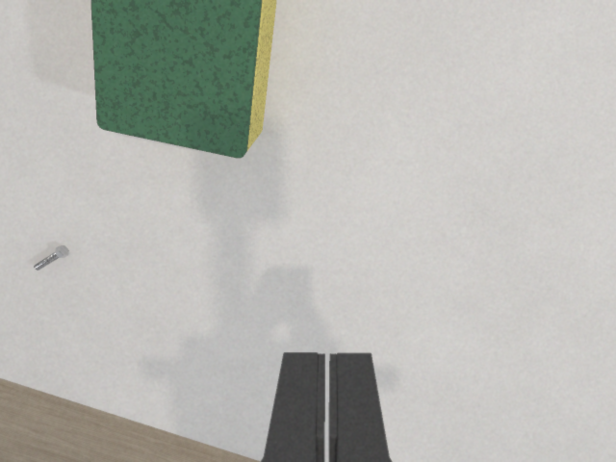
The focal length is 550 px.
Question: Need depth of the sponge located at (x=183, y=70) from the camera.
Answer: 223 mm.

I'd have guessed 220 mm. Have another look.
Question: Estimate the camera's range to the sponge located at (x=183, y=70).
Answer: 223 mm.

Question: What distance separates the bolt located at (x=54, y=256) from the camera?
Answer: 319 mm.

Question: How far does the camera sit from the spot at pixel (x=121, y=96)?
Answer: 233 mm.

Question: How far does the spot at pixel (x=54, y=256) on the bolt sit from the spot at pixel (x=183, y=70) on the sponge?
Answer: 156 mm.

